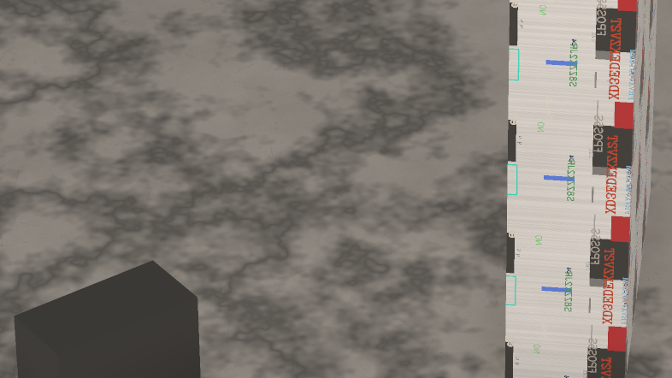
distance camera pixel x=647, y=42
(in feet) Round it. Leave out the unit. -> 7
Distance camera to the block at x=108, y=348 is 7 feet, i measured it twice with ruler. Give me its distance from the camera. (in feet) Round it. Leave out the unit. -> 7
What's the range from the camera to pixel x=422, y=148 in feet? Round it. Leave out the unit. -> 8
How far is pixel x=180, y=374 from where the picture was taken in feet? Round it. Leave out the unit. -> 7
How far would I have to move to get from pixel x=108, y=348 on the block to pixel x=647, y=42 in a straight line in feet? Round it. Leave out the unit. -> 1
